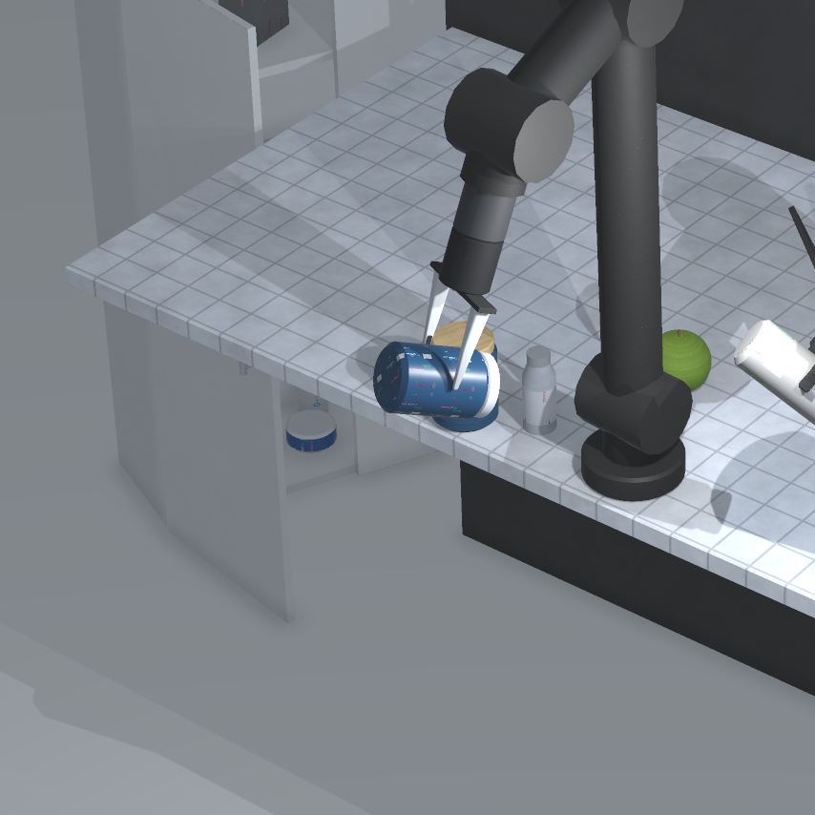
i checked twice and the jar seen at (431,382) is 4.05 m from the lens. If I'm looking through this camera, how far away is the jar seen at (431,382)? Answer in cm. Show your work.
Depth = 405.0 cm, as given
Answer: 405.0 cm
